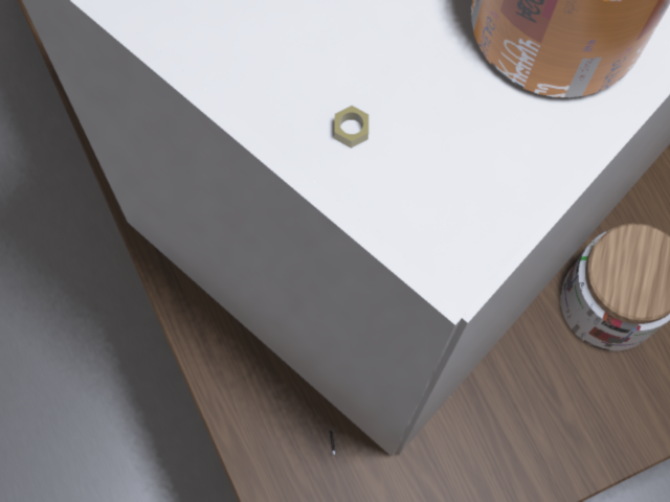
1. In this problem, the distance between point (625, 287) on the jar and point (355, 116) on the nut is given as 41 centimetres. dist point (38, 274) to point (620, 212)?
about 92 centimetres
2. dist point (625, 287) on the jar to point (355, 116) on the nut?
41 centimetres
